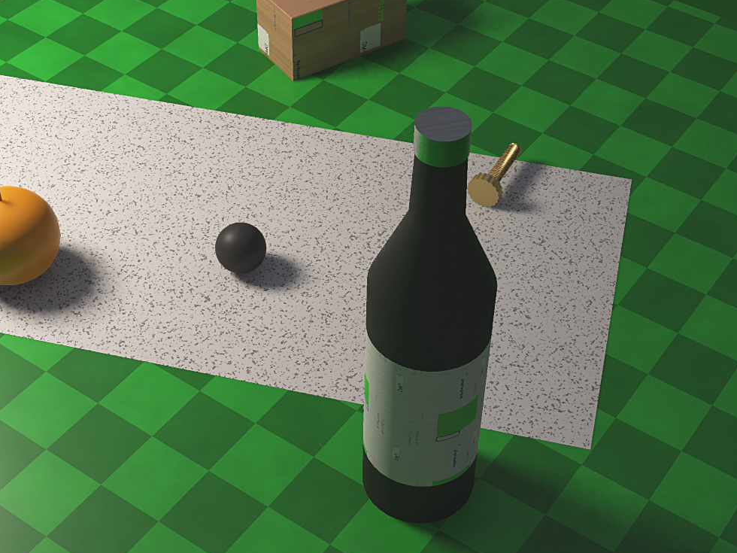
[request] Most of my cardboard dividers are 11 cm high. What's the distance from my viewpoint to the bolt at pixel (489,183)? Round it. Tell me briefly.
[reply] Approximately 107 cm.
